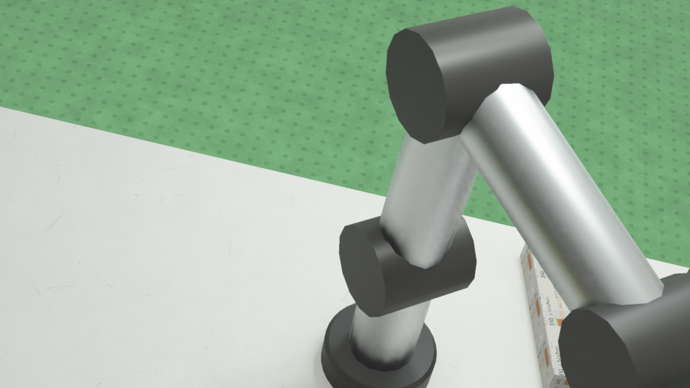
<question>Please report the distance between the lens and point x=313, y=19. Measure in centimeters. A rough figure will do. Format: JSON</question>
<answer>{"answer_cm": 278}</answer>
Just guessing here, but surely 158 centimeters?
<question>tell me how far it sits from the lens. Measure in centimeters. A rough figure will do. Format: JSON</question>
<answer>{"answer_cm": 278}</answer>
